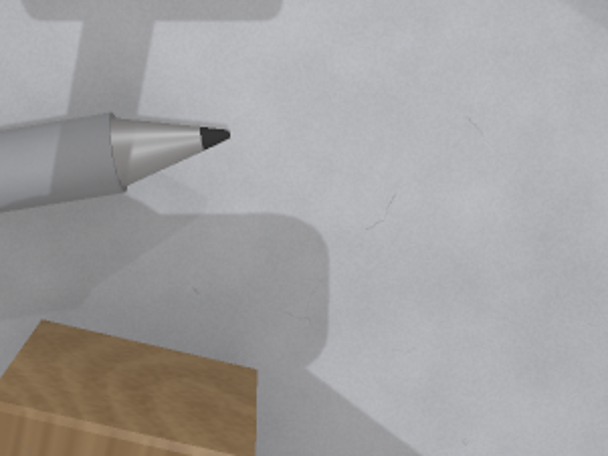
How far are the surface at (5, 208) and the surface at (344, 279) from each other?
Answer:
3.3 inches
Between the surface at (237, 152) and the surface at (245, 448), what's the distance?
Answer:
2.9 inches
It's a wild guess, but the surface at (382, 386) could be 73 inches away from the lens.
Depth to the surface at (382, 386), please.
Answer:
10.2 inches
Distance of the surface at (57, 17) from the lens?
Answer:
9.3 inches
